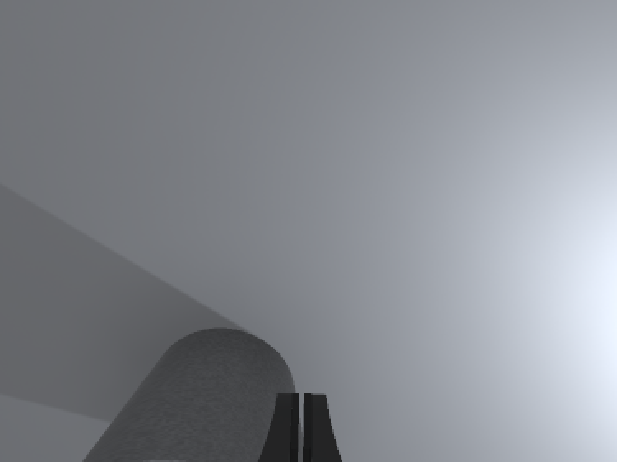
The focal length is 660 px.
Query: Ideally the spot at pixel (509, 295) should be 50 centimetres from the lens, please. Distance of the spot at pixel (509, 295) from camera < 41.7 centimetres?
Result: Yes.
